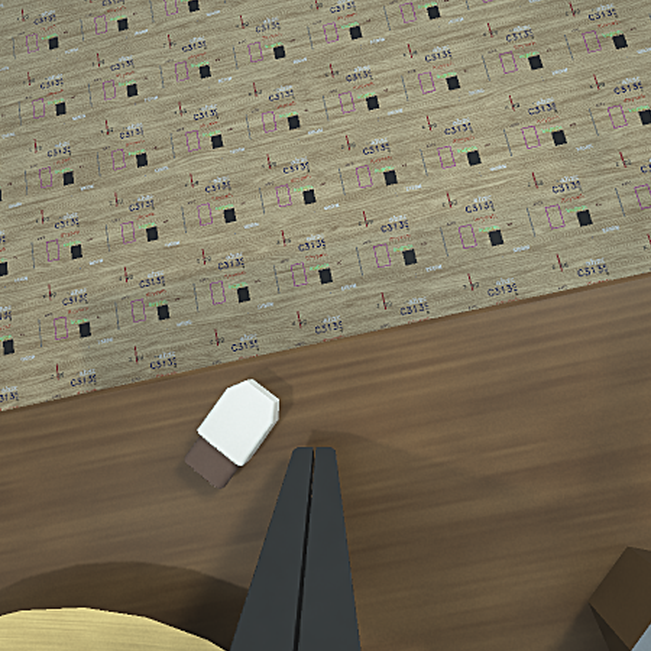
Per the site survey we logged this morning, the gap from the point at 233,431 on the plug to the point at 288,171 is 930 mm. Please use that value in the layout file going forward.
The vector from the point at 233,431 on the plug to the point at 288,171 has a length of 930 mm.
